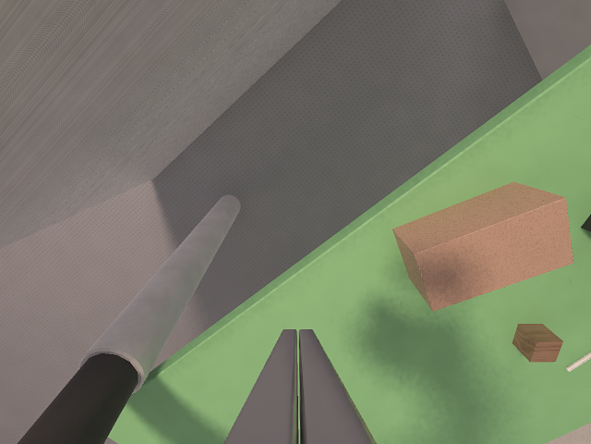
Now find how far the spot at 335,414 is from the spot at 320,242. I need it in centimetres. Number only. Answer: 114.7
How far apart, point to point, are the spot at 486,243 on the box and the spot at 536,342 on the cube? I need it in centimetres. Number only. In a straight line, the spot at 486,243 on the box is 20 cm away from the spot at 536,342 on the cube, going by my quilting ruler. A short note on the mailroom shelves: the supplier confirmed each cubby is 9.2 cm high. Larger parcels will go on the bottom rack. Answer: 20
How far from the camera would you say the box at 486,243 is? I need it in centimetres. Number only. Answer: 28.5
